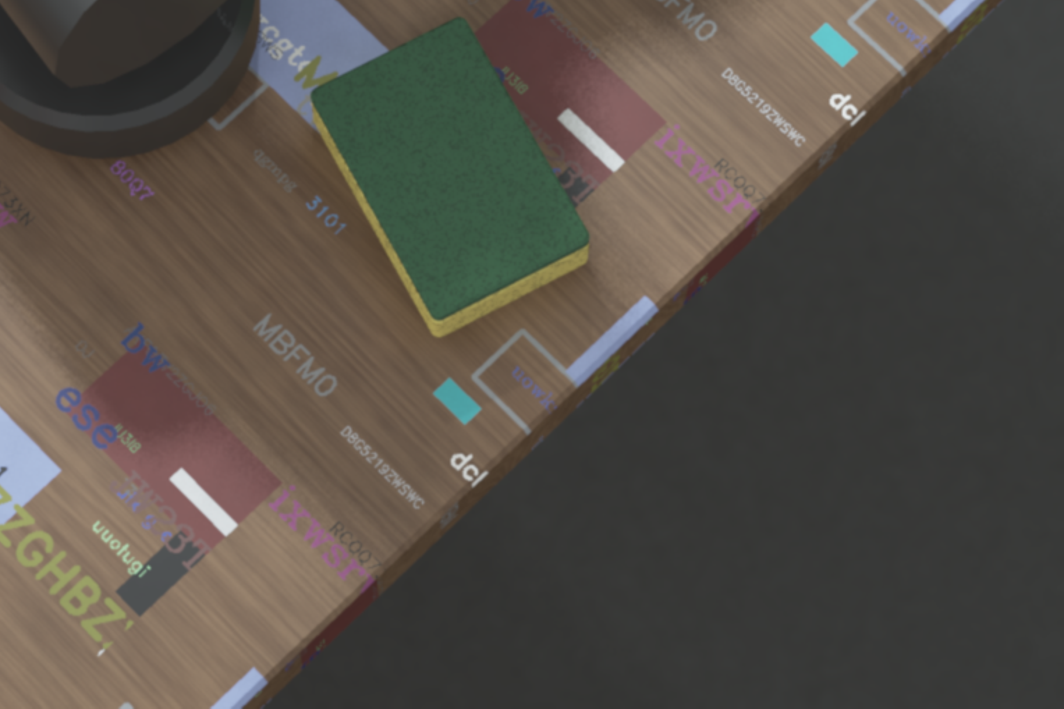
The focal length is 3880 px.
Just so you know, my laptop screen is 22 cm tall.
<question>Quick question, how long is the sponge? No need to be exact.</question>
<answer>9 cm.</answer>
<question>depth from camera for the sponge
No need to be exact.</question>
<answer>128 cm.</answer>
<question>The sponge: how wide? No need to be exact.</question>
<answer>6 cm.</answer>
